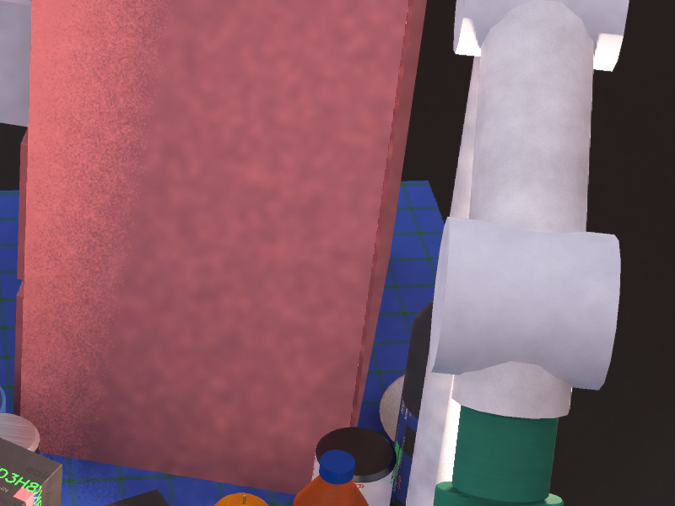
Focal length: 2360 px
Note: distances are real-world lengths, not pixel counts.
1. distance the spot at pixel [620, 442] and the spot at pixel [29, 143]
Roughly 158 cm in a straight line.
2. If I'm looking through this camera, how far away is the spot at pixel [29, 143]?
Depth: 205 cm.
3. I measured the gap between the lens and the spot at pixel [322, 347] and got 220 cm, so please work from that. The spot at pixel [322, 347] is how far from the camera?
The stated value is 220 cm.
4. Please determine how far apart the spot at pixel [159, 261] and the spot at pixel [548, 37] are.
Straight line: 59 cm.
